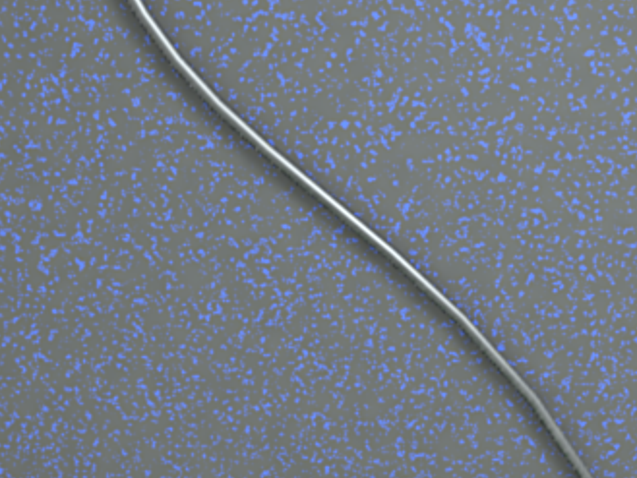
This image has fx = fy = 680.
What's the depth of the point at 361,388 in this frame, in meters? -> 0.247 m
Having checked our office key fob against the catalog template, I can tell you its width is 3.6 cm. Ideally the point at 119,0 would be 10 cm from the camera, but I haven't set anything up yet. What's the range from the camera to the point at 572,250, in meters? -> 0.223 m
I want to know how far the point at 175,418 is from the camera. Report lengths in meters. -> 0.259 m
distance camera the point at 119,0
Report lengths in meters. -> 0.214 m
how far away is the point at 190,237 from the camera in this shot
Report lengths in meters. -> 0.235 m
